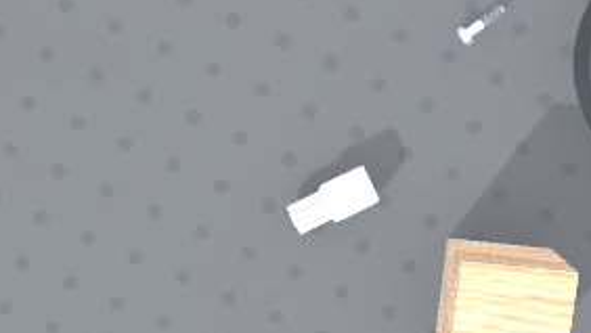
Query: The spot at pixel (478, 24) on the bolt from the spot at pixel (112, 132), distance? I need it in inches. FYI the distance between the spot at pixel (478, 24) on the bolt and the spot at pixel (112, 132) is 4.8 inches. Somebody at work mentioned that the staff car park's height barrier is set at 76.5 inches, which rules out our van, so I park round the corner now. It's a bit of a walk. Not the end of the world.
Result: 4.8 inches.
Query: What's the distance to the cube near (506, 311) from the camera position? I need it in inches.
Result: 10 inches.
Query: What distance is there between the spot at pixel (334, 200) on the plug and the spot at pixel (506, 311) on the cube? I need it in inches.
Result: 2.5 inches.
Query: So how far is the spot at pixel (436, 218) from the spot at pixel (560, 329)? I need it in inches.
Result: 2.2 inches.
